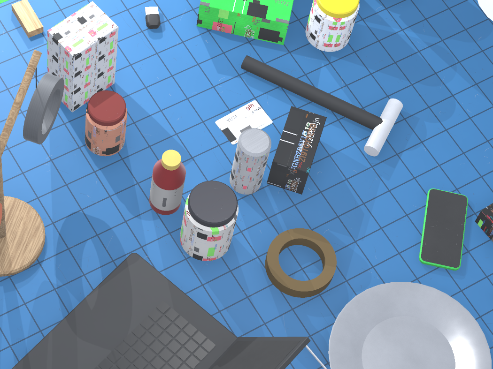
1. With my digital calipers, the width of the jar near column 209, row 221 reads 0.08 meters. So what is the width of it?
0.08 meters
